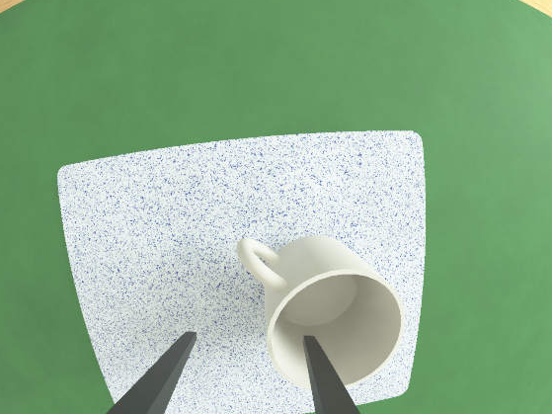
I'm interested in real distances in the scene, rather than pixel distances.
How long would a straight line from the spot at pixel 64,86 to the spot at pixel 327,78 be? That's roughly 256 mm.
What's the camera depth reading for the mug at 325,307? The mug at 325,307 sits about 261 mm away.
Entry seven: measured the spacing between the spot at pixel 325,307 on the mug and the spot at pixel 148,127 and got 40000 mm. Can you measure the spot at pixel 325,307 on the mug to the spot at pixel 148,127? 40000 mm can't be right. It looks like about 228 mm.
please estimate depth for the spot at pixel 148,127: The spot at pixel 148,127 sits about 240 mm away.
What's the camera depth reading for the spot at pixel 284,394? Looks like 275 mm.
